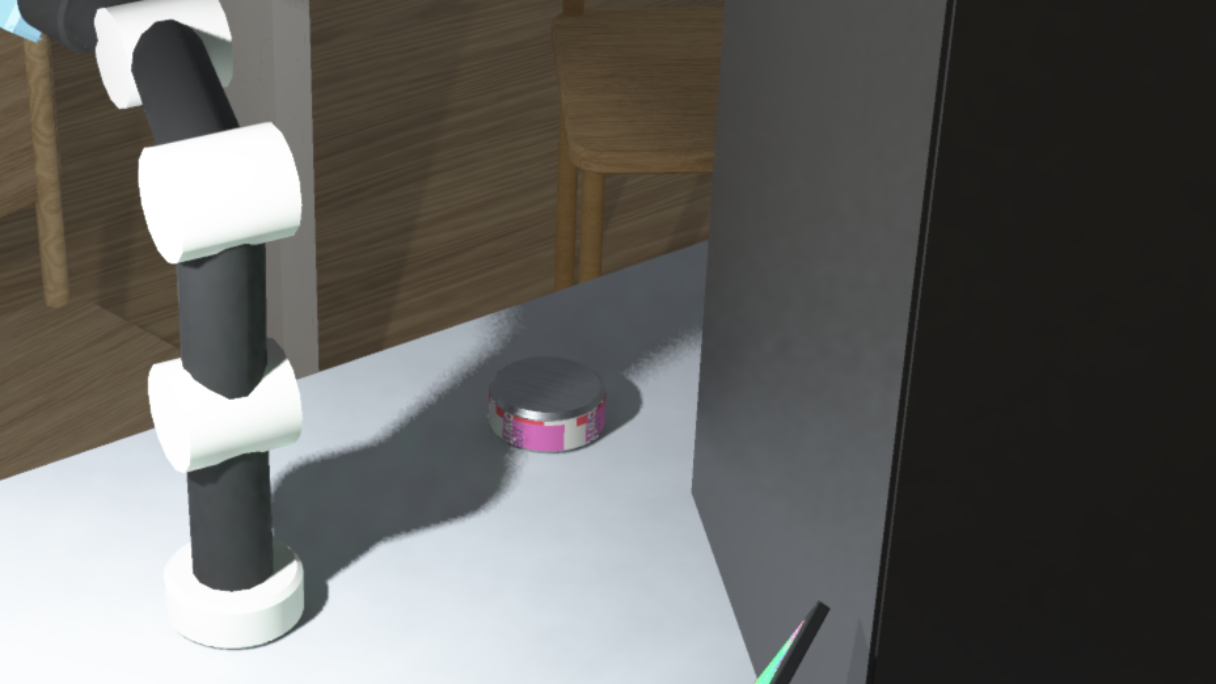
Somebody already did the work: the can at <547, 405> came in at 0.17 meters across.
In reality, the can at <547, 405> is 0.17 meters wide.
